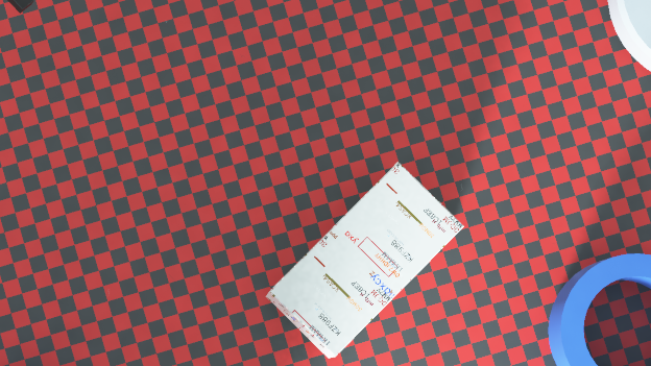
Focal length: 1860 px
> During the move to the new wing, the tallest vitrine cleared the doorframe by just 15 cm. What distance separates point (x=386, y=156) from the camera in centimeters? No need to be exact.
Approximately 138 cm.
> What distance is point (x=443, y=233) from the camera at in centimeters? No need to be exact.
Approximately 130 cm.
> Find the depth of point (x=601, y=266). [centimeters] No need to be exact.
Approximately 133 cm.
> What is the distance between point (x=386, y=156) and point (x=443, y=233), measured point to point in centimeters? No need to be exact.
Approximately 10 cm.
